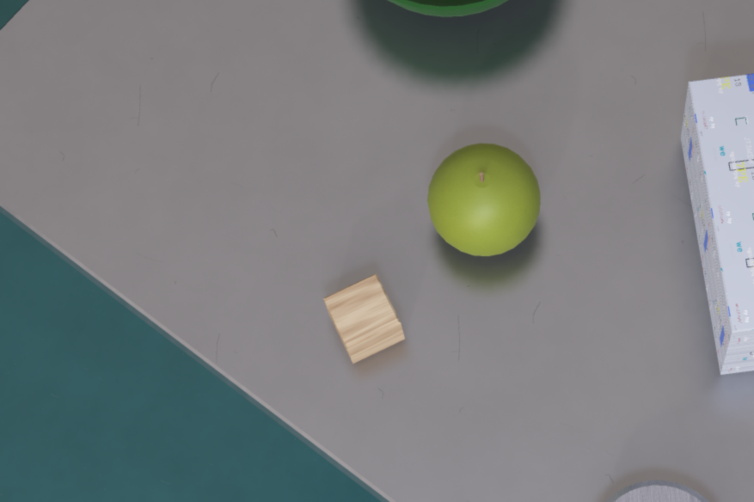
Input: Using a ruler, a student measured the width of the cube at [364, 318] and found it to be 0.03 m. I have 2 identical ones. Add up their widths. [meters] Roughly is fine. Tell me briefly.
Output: It works out to 0.06 m.
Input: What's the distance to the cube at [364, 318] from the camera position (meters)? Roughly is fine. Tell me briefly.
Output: The camera is 0.97 m from the cube at [364, 318].
